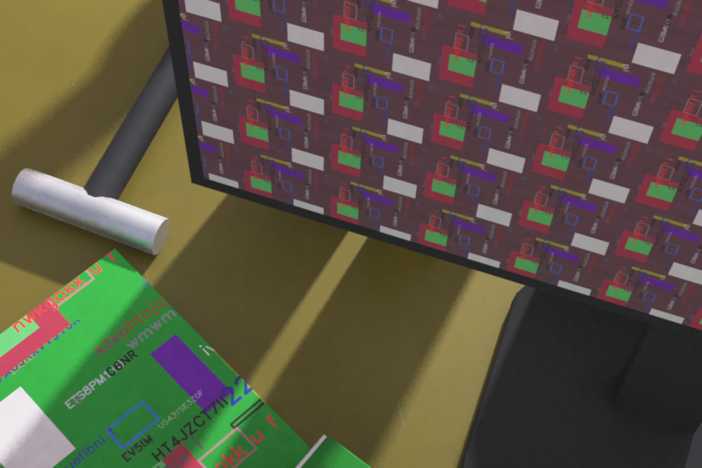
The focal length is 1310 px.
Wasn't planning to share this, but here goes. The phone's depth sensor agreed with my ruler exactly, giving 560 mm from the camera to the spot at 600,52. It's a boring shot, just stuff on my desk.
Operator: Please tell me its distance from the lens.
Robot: 560 mm
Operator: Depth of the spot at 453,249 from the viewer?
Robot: Roughly 740 mm
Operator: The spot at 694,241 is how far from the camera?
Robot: Roughly 654 mm
